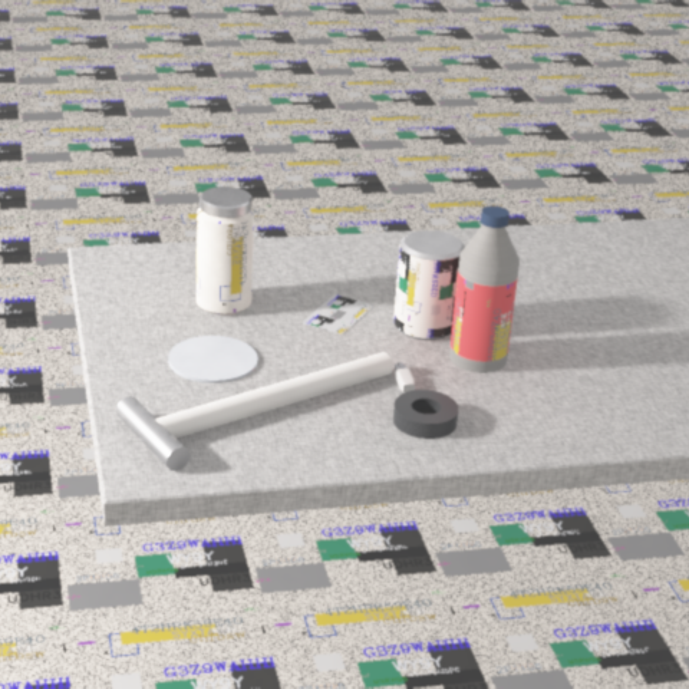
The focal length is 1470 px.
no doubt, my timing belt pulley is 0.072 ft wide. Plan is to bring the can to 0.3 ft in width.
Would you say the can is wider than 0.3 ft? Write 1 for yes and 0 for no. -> 0
